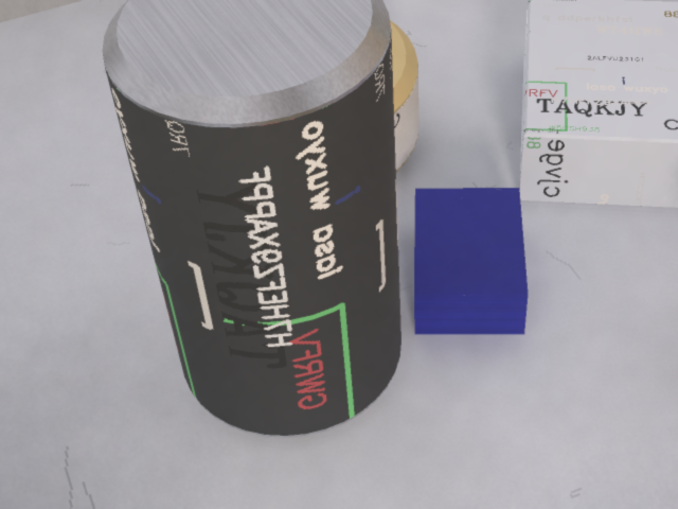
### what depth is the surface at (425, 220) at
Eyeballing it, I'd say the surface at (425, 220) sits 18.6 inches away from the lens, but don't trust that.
14.1 inches

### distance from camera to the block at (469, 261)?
13.6 inches

